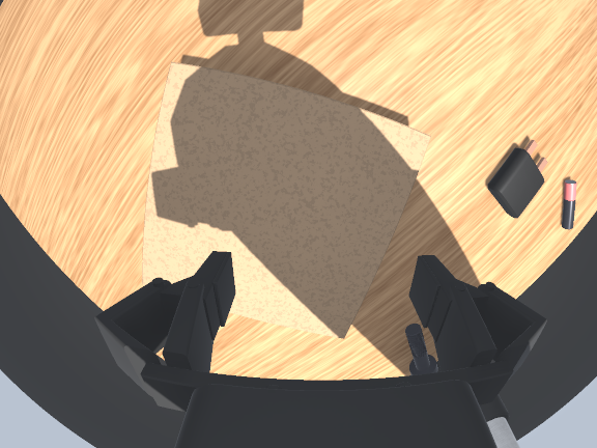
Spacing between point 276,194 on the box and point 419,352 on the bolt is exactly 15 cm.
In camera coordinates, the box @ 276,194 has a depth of 12.7 cm.
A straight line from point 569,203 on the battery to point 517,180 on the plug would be 6.9 cm long.
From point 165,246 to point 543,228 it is 25.1 cm.
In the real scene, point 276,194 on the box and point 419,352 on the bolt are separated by 15 cm, point to point.
